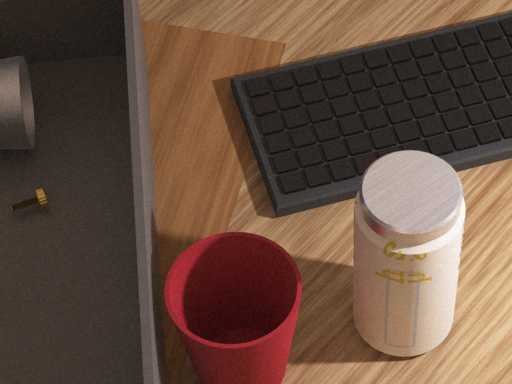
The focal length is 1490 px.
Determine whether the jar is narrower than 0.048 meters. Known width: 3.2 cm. Yes.
